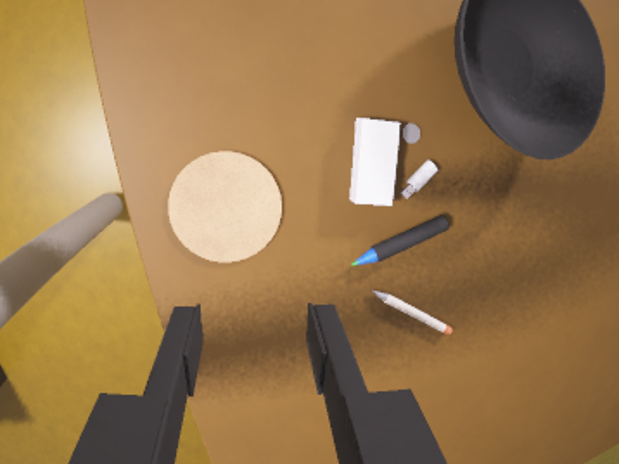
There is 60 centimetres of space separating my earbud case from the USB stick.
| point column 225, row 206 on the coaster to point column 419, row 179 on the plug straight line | 17.8 centimetres |
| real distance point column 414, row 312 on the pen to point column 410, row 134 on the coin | 18 centimetres |
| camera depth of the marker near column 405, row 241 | 36.8 centimetres |
